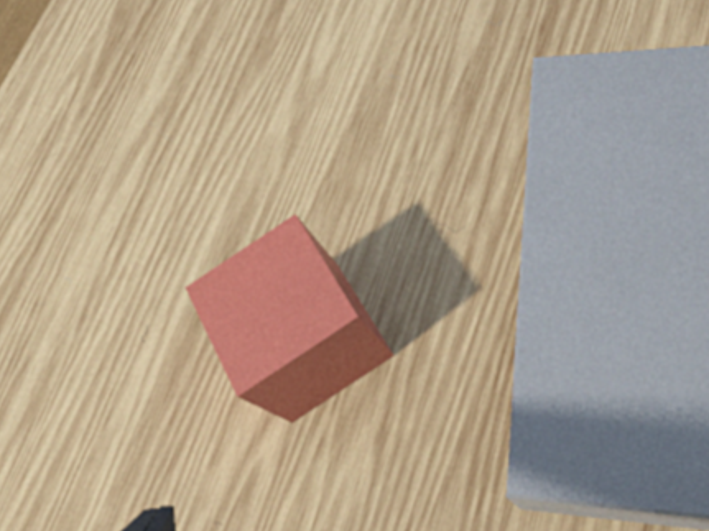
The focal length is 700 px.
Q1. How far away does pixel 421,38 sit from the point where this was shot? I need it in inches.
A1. 9.8

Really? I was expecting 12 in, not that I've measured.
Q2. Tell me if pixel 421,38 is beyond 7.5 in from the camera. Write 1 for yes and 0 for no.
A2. 1

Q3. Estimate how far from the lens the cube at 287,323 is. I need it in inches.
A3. 7.1

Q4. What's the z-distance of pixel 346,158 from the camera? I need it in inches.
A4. 9.4

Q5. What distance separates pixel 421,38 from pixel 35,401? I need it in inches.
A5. 7.2

